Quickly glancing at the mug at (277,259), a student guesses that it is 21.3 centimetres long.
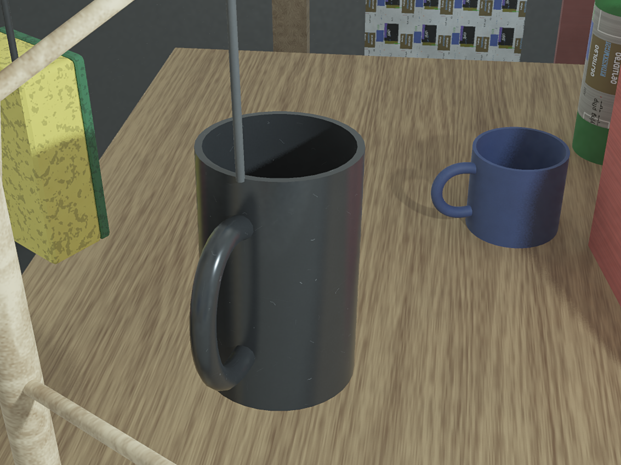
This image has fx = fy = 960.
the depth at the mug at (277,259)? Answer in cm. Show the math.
Real size ≈ 12.6 cm
Endpoints: (272, 411), (280, 111)
Size in the image = √((280 − 272)² + (411 − 111)²) = 300 px
Distance = focal length × real size ÷ size in the image = 960 × 12.6 ÷ 300 = 40.3 cm
